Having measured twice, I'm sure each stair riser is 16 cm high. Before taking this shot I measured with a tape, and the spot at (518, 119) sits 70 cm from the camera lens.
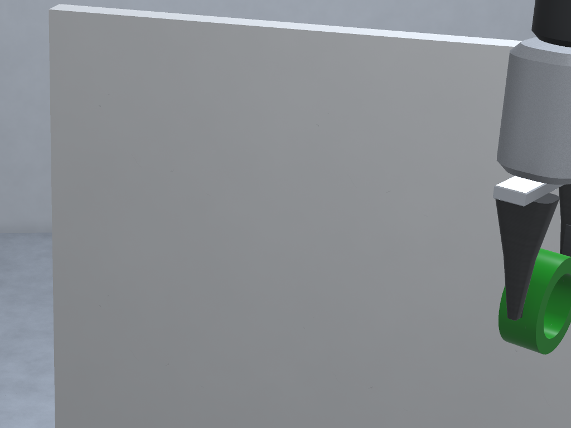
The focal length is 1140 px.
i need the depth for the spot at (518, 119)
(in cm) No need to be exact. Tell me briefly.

The camera sees the spot at (518, 119) at a depth of 70 cm.

